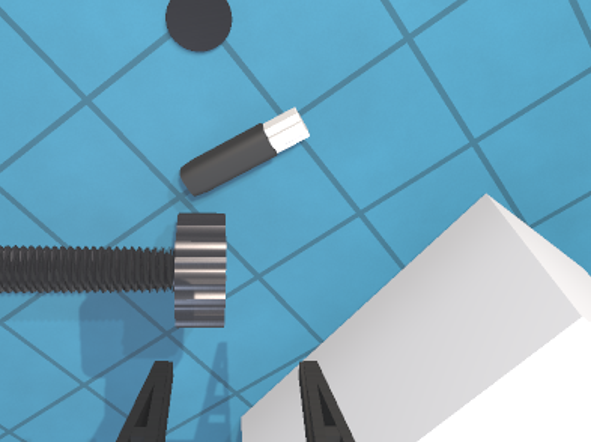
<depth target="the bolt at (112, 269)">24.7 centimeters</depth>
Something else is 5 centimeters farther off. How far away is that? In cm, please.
29.7 centimeters.
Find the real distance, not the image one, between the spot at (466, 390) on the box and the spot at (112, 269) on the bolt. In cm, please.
14.9 centimeters.
